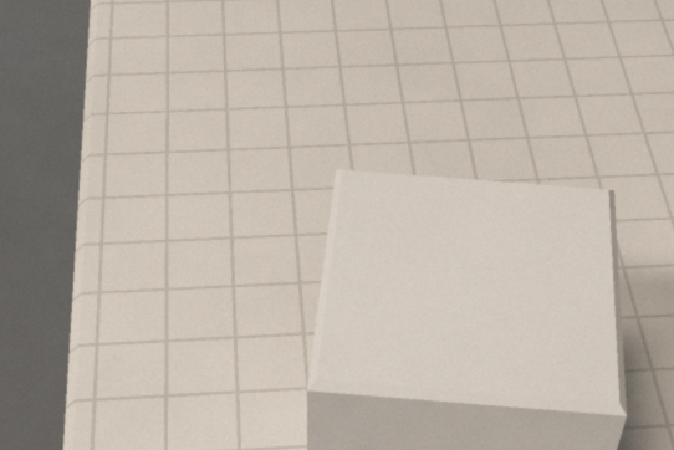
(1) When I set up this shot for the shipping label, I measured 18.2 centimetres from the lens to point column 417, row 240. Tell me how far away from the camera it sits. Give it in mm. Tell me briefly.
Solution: The stated value is 182 mm.
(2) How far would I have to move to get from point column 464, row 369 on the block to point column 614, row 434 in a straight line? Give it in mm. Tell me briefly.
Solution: It comes to 20 mm.
